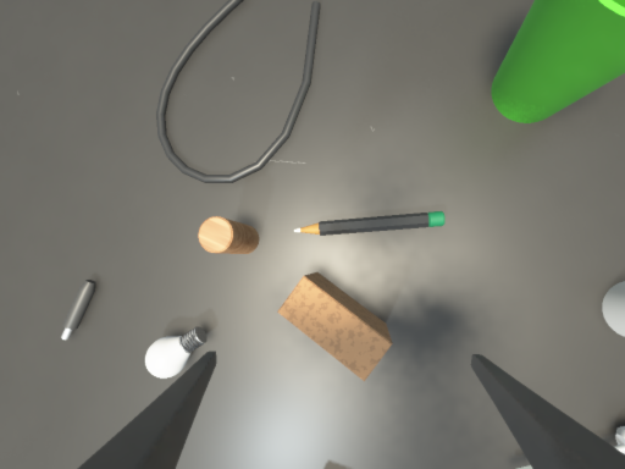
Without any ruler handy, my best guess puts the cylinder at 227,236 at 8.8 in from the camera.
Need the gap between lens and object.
About 8.1 in.
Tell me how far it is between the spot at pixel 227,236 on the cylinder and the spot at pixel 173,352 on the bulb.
Approximately 3.9 in.
